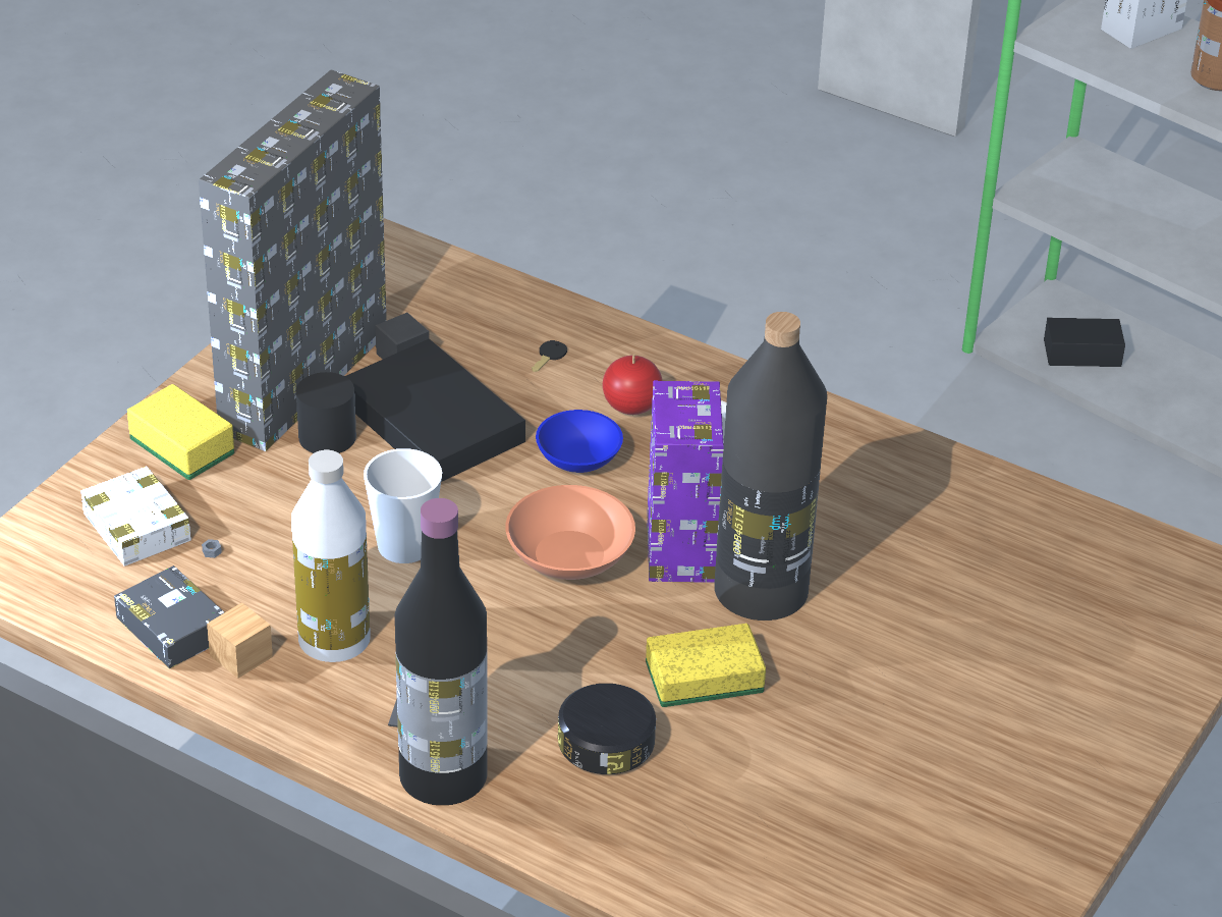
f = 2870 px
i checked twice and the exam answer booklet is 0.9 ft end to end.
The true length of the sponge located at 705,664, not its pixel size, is 0.3 ft.
